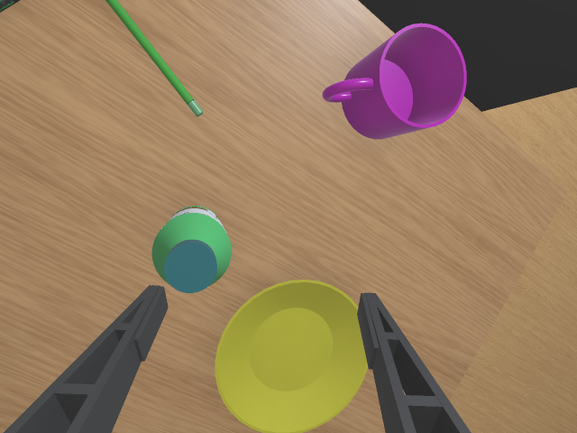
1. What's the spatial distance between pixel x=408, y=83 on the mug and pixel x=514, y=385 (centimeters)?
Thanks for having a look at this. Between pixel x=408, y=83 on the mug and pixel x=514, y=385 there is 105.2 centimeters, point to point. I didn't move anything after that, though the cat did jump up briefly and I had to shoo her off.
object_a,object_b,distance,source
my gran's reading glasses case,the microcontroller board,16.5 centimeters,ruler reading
It comes to 105.2 centimeters.
